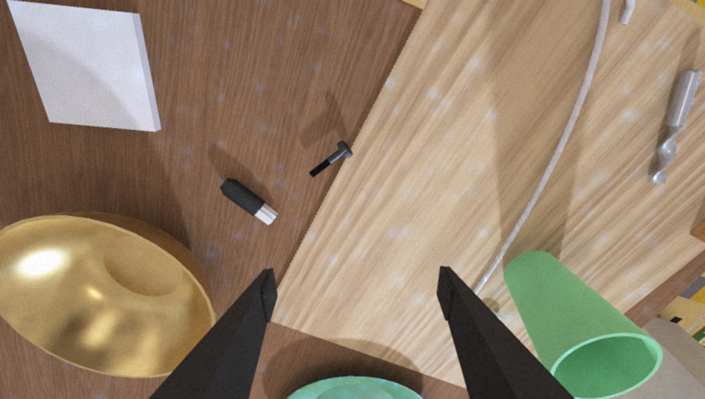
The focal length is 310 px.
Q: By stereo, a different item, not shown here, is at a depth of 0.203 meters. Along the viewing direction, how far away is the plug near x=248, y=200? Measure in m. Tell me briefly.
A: About 0.261 meters.
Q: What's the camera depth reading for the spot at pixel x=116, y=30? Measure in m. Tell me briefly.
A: Close to 0.208 meters.
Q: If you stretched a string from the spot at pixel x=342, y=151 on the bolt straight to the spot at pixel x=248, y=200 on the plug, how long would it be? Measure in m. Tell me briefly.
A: About 0.091 meters, straight-line.
